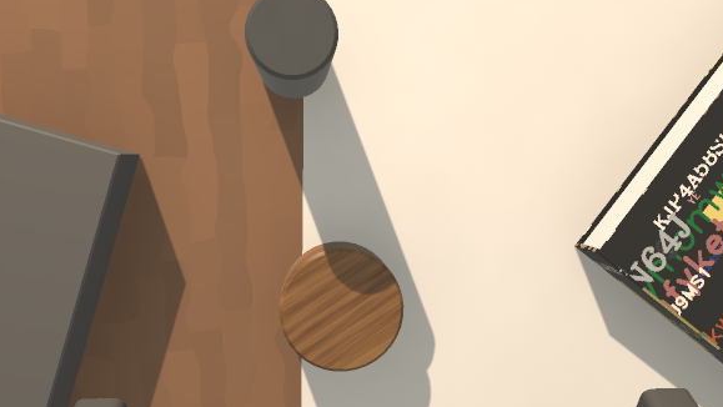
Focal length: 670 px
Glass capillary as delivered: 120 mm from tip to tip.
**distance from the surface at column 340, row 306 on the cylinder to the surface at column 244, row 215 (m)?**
It's about 0.055 m.

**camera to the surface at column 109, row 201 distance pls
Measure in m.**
0.237 m or so.

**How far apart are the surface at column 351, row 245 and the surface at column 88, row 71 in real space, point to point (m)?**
The distance is about 0.122 m.

